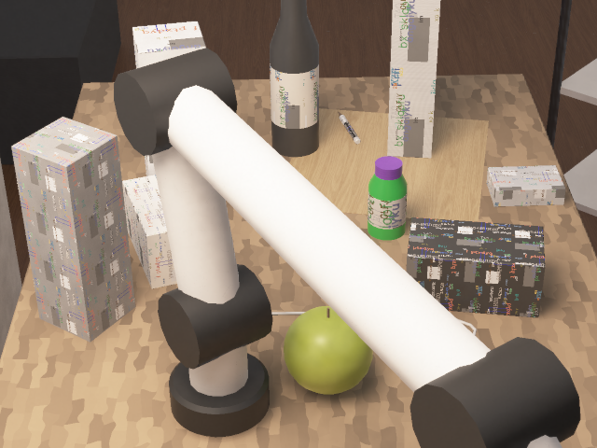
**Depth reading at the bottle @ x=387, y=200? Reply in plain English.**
Maybe 1.288 meters.

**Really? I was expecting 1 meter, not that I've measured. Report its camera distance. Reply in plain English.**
I'd estimate 1.288 meters.

